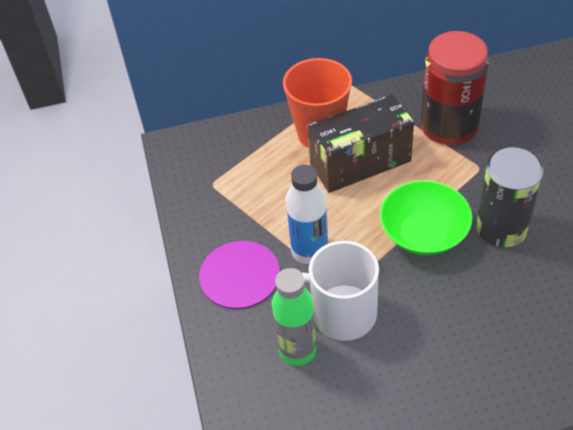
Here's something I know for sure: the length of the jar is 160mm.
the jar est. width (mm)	82
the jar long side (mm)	160
